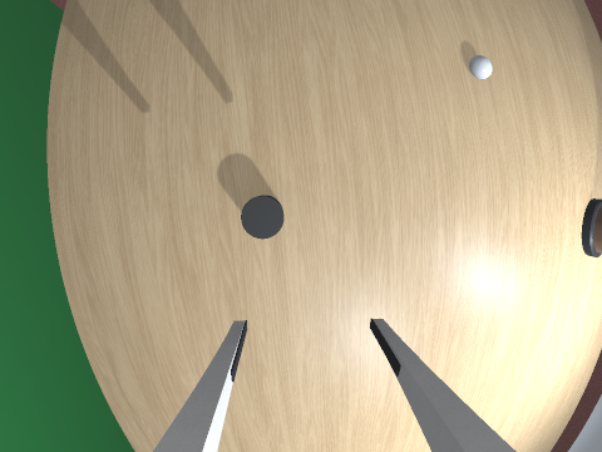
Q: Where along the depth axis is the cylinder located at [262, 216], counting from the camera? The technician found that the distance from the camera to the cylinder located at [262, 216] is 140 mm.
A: 140 mm
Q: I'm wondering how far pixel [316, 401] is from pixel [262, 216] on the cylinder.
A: 152 mm
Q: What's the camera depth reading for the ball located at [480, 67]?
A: 150 mm
